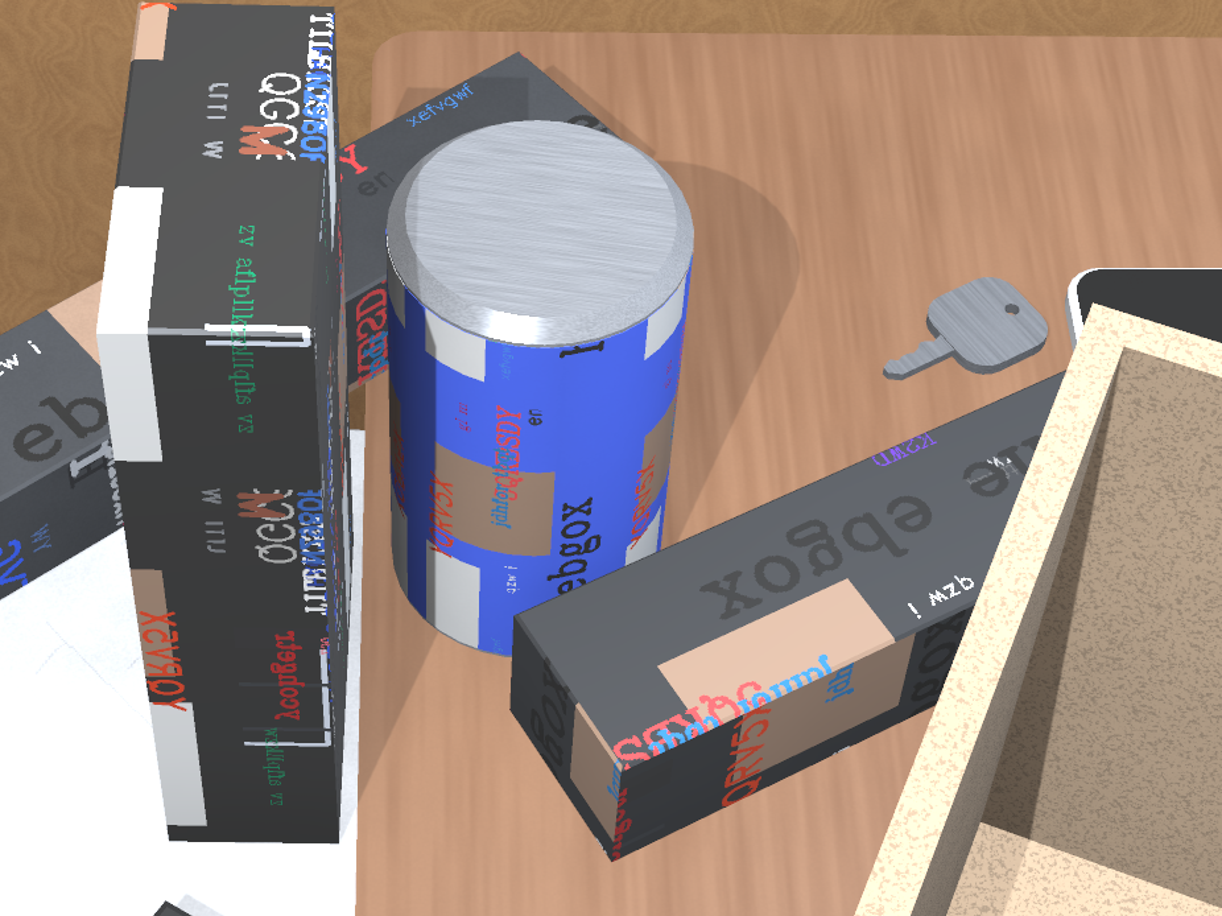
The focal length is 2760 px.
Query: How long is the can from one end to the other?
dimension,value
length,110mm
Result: 110mm
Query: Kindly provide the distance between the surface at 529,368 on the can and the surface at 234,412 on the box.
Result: 85mm
